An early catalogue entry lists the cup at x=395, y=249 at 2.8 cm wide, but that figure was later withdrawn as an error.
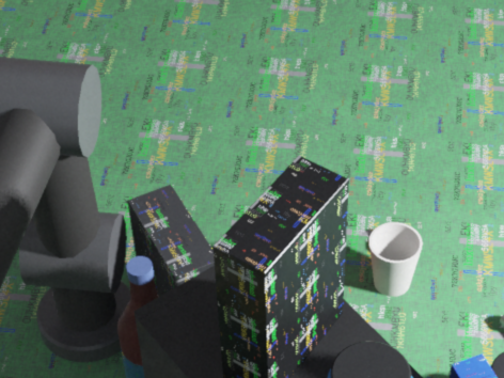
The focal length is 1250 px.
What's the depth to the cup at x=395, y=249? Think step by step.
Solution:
True span ≈ 6.5 cm
Edges: (372, 259), (418, 259)
Apparent span = 418 − 372 = 46 px
Distance = focal length × true span / apparent span = 1250 × 6.5 / 46 = 176.6 cm
